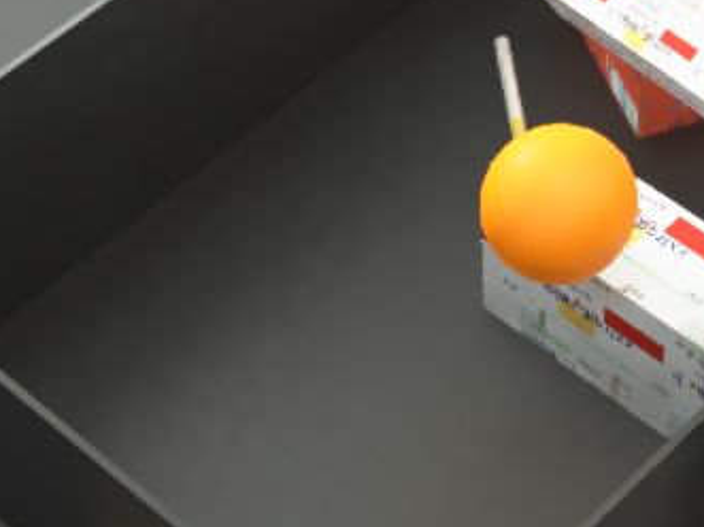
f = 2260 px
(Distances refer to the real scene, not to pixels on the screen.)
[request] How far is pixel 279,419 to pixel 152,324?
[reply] 0.1 metres
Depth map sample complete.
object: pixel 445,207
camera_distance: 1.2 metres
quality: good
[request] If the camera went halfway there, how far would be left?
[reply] 0.6 metres
